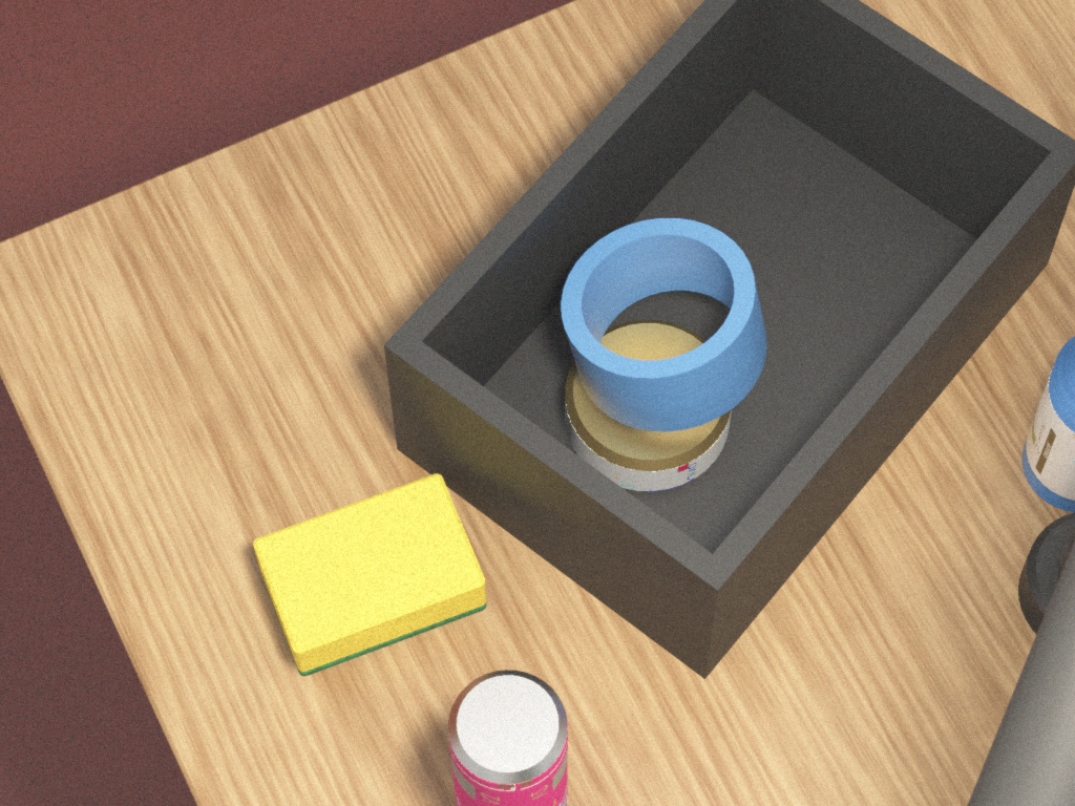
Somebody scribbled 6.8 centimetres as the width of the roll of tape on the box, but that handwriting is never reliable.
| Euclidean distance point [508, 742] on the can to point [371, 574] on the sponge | 16.9 centimetres |
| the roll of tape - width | 9.4 centimetres |
